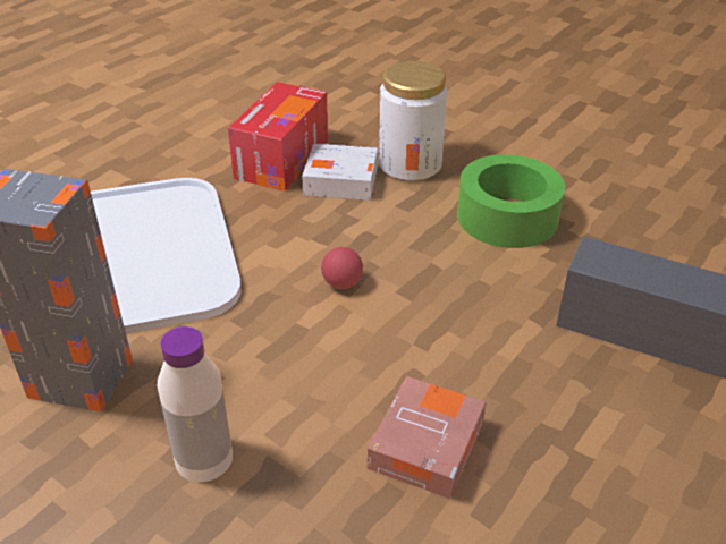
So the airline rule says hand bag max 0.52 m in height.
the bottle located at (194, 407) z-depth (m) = 0.61
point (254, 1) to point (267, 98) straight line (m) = 0.49
